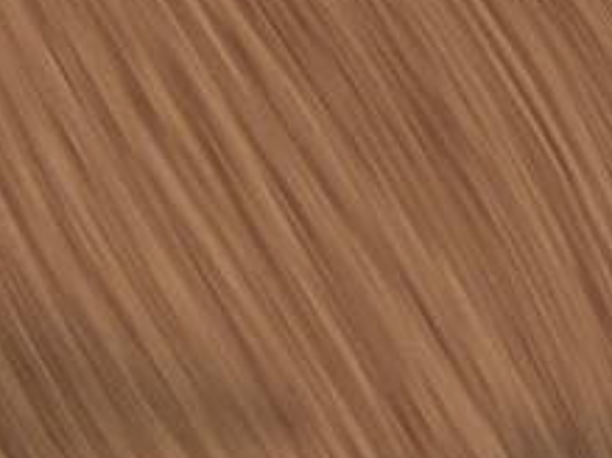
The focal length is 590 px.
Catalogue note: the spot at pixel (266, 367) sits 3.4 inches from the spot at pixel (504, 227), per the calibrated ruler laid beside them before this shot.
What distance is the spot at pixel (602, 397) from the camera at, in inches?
7.2
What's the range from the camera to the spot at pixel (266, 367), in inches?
6.9
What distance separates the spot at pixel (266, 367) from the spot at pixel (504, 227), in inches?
3.4
